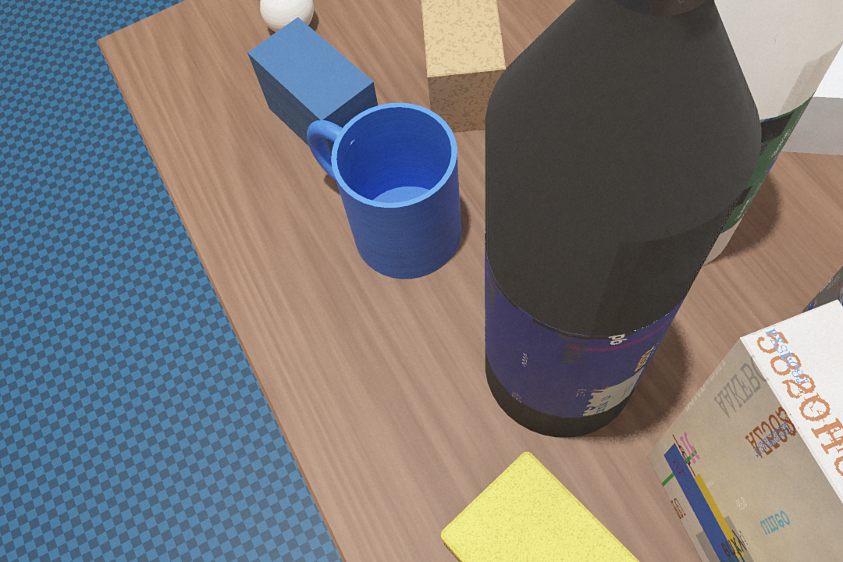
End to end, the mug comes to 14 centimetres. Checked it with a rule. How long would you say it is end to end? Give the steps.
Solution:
Real span ≈ 14.0 cm, as given
So the length is 14.0 cm.
